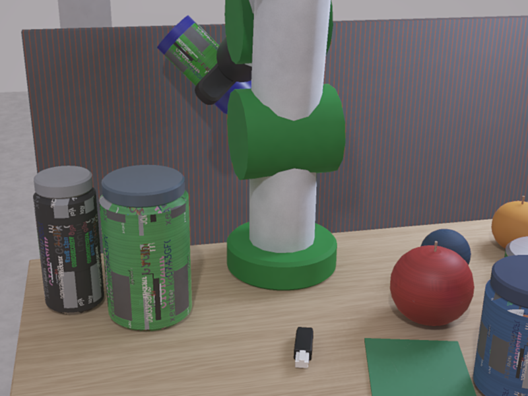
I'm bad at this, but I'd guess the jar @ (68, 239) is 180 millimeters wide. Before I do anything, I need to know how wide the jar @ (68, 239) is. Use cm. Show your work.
Distance ≈ 75.2 cm
Endpoints: (38, 243), (99, 237)
Size in pixels = √((99 - 38)² + (243 - 237)²) = 61 px
Focal length ≈ 750 px
Actual size = distance · size in pixels / focal length = 75.2 · 61 / 750 = 6.1 cm
